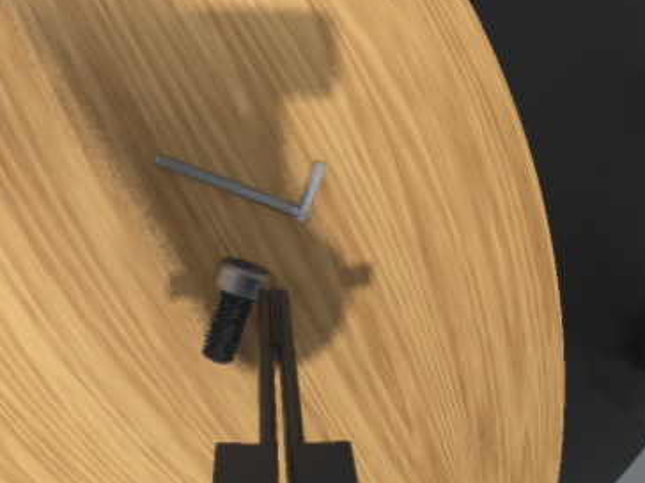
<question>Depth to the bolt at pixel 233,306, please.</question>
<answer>Looks like 15.9 centimeters.</answer>
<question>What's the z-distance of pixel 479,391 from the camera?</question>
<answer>The depth is 24.7 centimeters.</answer>
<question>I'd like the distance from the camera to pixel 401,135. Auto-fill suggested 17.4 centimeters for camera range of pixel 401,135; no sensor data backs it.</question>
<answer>Its depth is about 18.9 centimeters.</answer>
